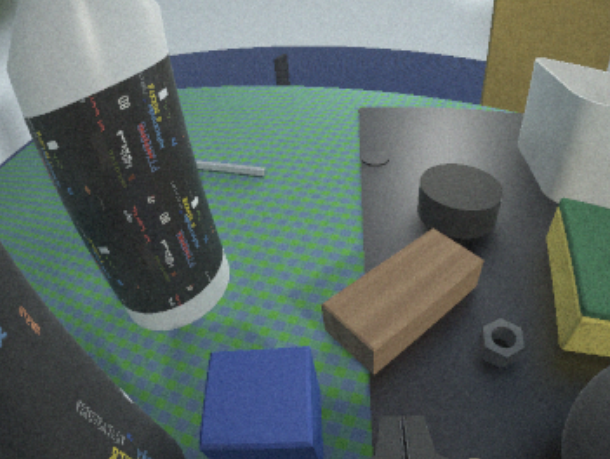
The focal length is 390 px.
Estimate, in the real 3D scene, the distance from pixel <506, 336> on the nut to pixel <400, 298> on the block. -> About 5.6 cm
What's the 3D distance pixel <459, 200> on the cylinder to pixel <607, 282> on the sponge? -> About 9.9 cm
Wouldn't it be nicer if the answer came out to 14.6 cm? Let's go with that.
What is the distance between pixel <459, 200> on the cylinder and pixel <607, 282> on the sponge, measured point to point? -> About 9.9 cm
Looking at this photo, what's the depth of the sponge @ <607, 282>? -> About 14.1 cm
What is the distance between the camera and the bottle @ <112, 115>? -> About 12.9 cm
